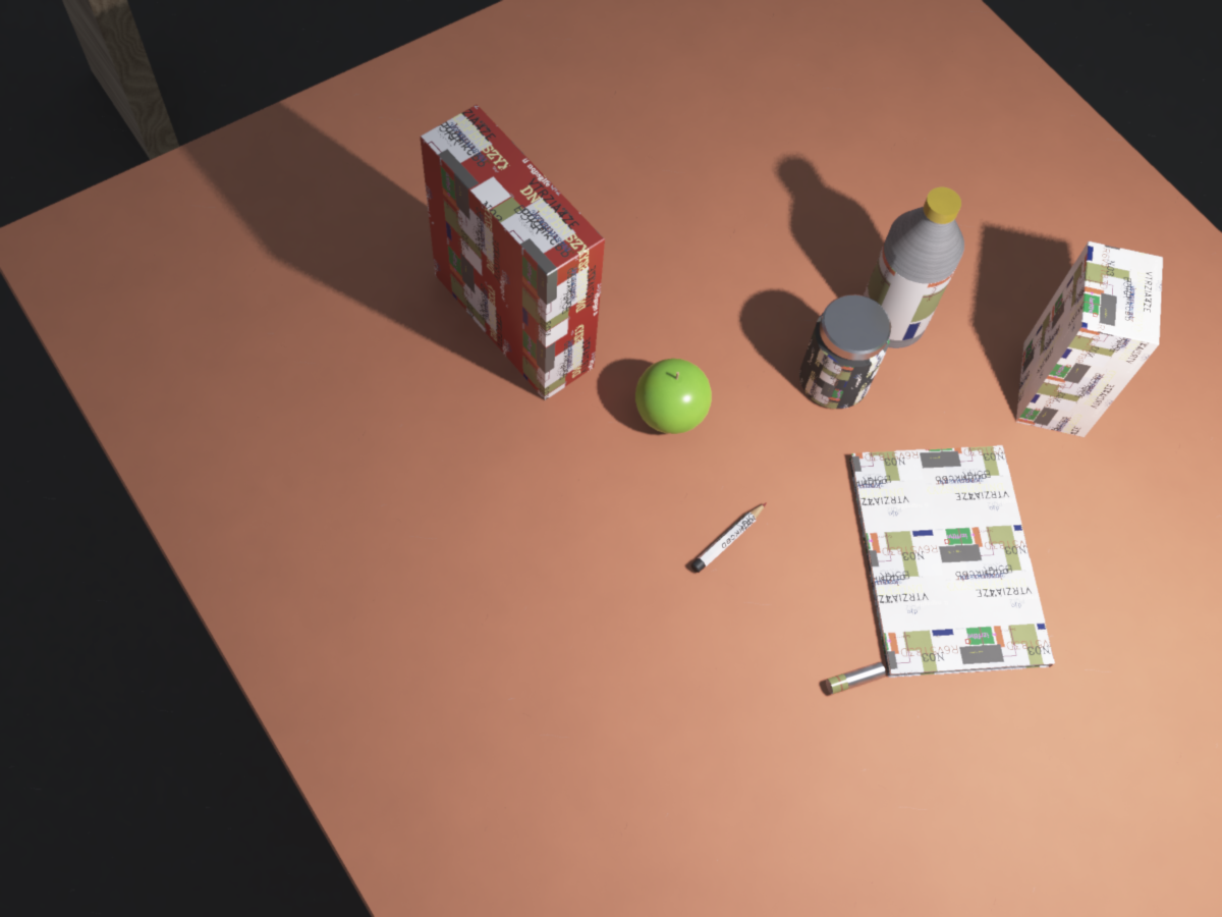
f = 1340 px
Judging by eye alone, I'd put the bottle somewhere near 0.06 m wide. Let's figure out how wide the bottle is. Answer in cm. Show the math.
Distance ≈ 121.0 cm
Edge pixels: (881, 249), (948, 282)
Size in pixels = √((948 - 881)² + (282 - 249)²) = 75 px
Actual size = distance · size in pixels / focal length = 121.0 · 75 / 1340 = 6.8 cm
